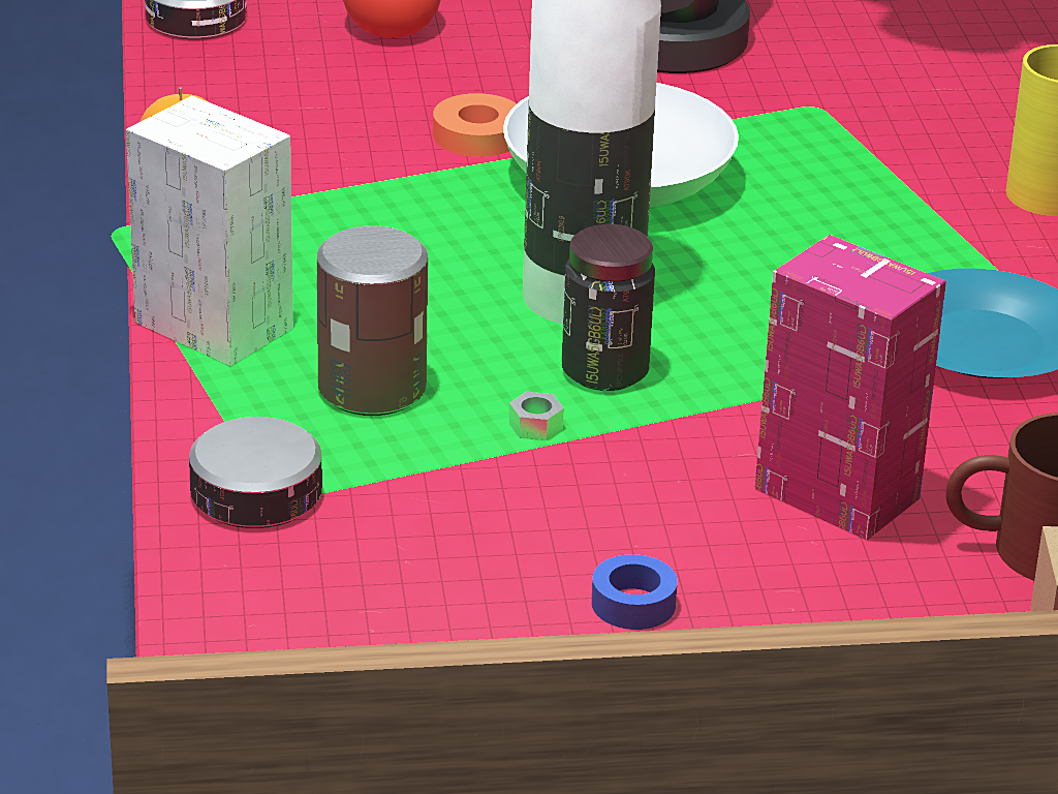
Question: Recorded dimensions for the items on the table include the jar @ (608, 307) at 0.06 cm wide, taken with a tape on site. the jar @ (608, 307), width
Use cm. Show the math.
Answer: 0.06 cm can't be right, so I'll go by the picture.
Depth ≈ 204.6 cm
Endpoints: (564, 305), (652, 309)
Span in the image = √((652 - 564)² + (309 - 305)²) = 88 px
Focal length ≈ 3020 px
True span = depth × span in the image / focal length = 204.6 × 88 / 3020 = 6.0 cm
